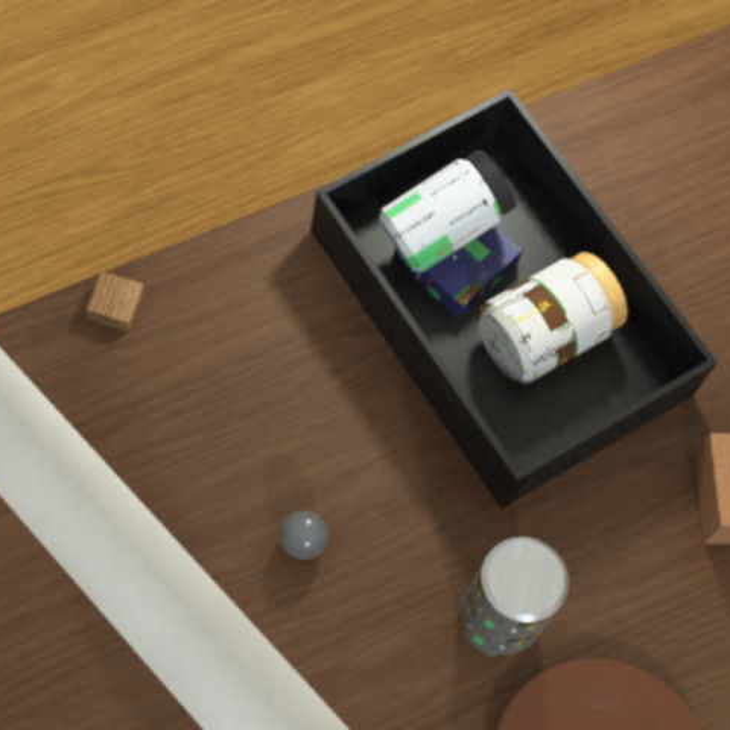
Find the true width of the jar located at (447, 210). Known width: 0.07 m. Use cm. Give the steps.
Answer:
Physical size ≈ 7.0 cm, as given
Answer: 7.0 cm
